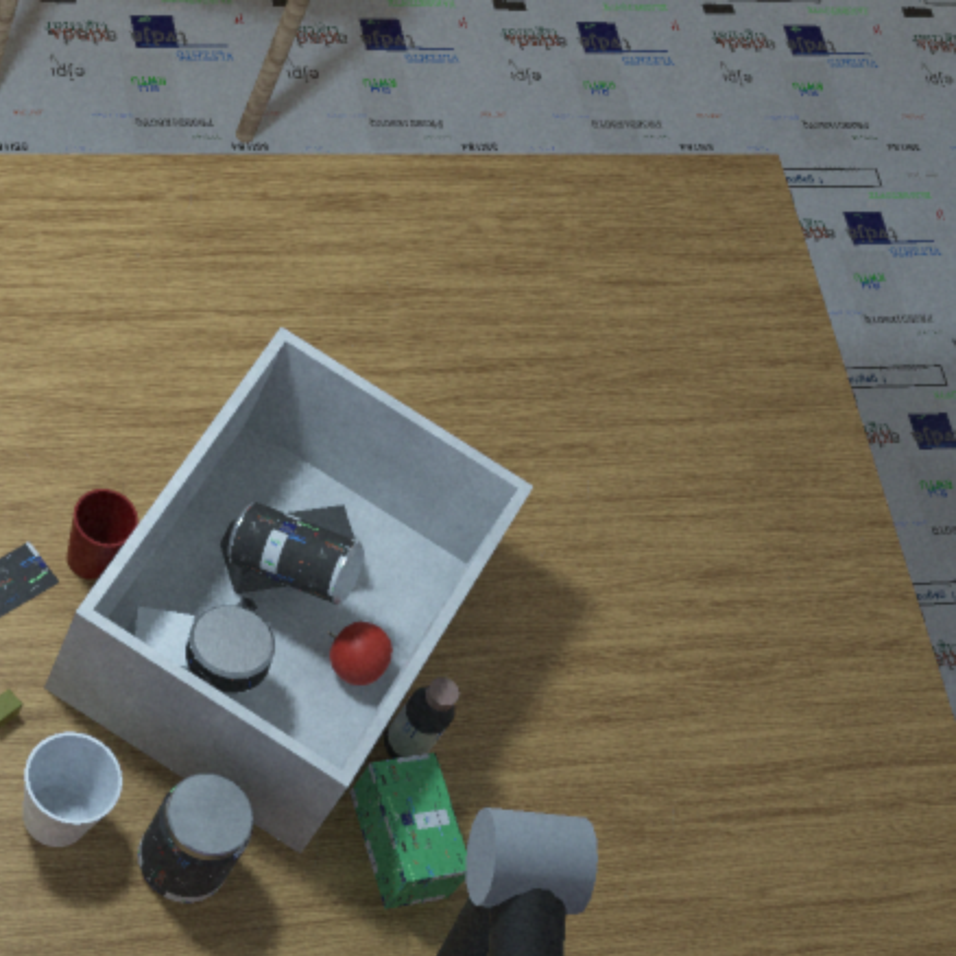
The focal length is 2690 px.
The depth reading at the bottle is 8.6 feet.
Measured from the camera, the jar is 8.1 feet away.
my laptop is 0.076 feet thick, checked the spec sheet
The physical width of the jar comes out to 0.3 feet.
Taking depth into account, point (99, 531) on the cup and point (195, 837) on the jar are 1.3 feet apart.
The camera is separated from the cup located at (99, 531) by 8.9 feet.
